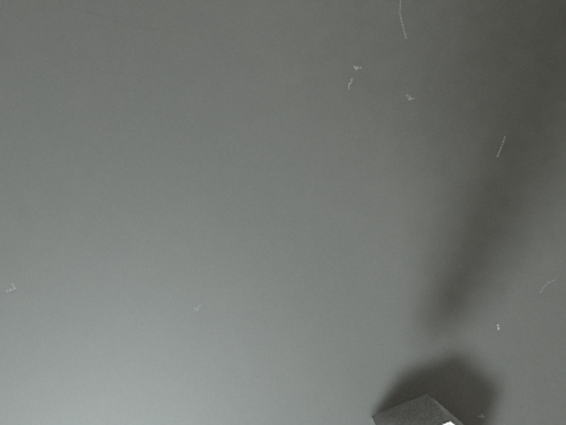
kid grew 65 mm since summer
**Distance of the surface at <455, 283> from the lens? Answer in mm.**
176

